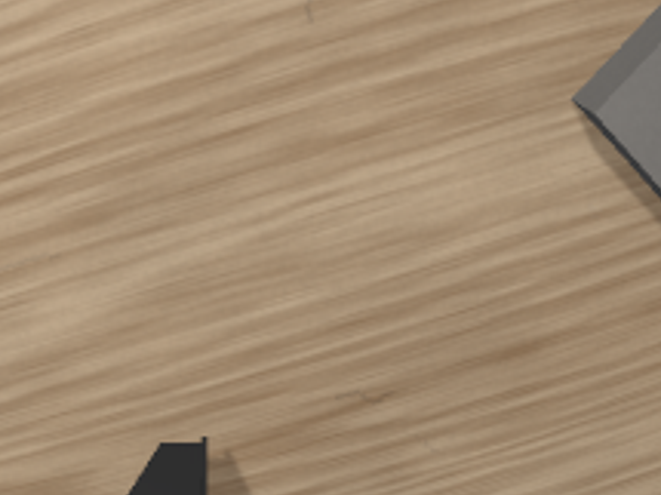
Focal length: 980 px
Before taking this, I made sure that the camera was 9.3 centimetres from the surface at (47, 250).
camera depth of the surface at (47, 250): 9.3 centimetres
